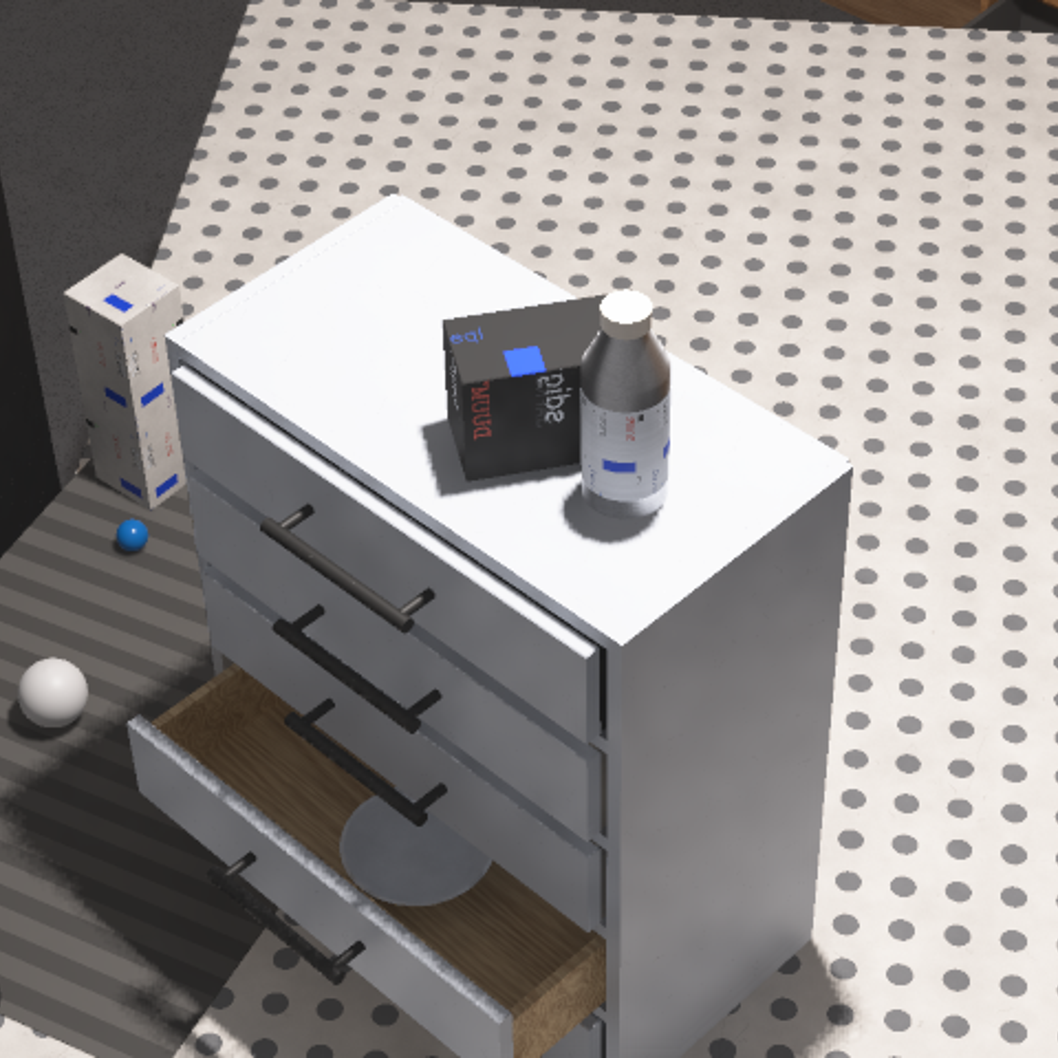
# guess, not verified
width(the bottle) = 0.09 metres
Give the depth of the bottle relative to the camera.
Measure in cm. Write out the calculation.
Physical size ~ 5.1 cm
Edges: (583, 404), (668, 404)
Size in pixels = 668 - 583 = 85 px
Focal length ~ 2670 px
Distance = focal length * physical size / size in pixels = 2670 * 5.1 / 85 = 160.2 cm
